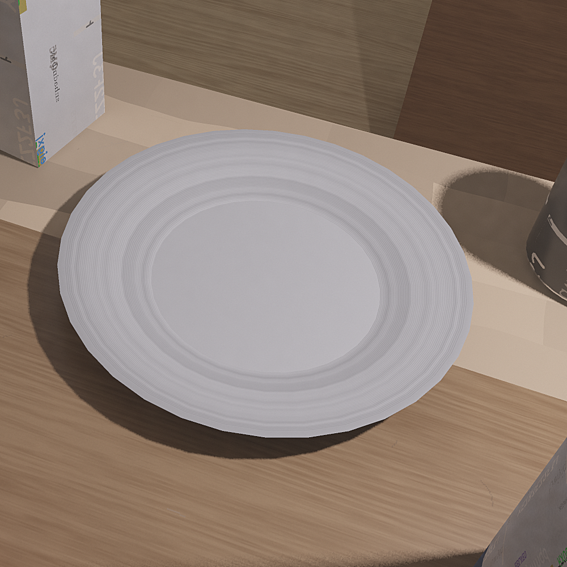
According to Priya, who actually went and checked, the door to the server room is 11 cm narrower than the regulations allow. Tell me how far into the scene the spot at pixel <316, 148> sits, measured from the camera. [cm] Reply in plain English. It's about 47.5 cm away.
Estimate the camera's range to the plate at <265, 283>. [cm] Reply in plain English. It's roughly 41.9 cm from the lens.
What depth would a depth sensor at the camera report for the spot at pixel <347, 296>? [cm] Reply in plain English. That's 42 cm.
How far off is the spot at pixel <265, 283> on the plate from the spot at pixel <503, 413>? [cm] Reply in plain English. Roughly 13.3 cm in a straight line.
